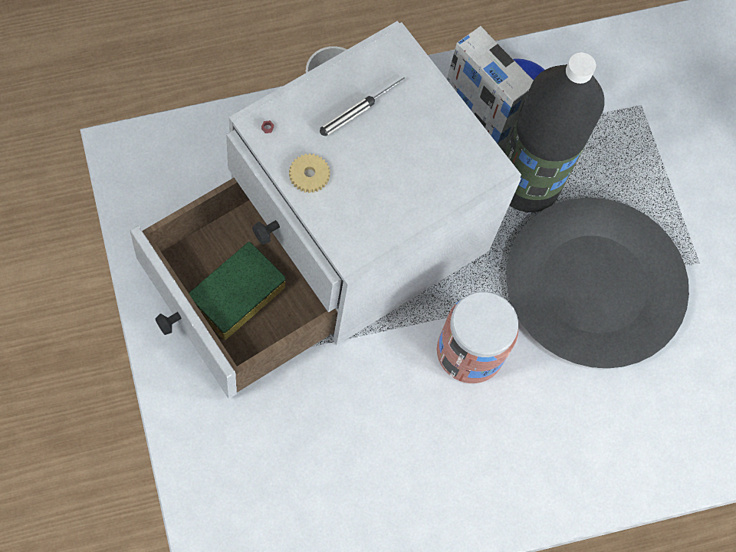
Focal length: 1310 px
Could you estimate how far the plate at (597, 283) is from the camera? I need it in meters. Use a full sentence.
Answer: The camera depth at the plate at (597, 283) is 1.69 m.
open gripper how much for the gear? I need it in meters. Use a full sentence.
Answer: The span of the gear from edge to edge is 0.05 m.
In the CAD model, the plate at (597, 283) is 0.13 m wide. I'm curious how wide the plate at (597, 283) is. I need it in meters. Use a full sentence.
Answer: Width-wise, the plate at (597, 283) comes in at 0.13 m.
